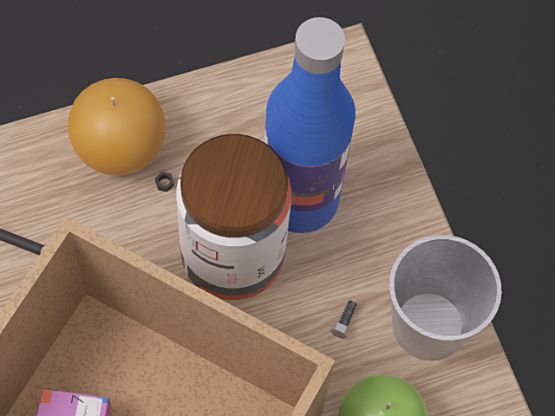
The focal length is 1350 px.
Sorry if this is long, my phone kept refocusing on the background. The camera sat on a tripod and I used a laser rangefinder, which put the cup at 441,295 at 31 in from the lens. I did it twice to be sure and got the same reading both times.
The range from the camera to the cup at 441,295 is 31 in.
